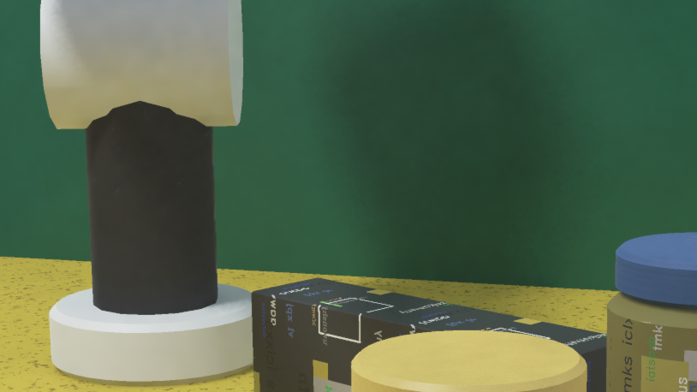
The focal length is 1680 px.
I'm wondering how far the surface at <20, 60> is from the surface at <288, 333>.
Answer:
62.2 centimetres
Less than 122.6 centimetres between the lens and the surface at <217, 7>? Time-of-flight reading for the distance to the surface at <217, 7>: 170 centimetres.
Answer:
no
